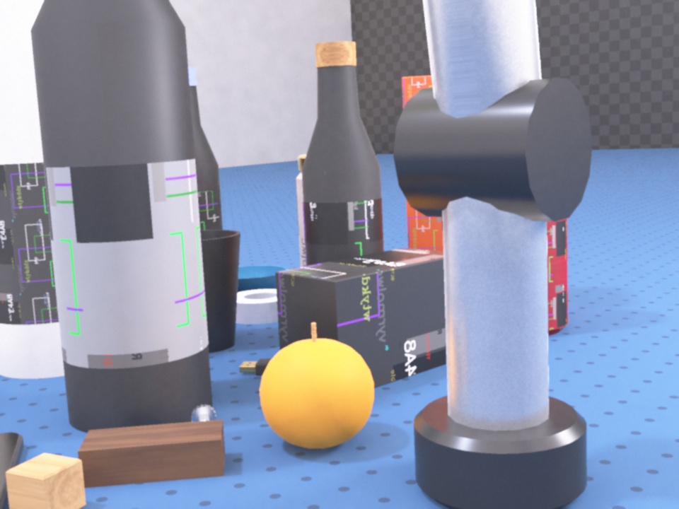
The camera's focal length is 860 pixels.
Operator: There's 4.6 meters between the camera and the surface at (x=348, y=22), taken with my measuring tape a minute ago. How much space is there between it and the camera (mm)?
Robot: 4600 millimetres
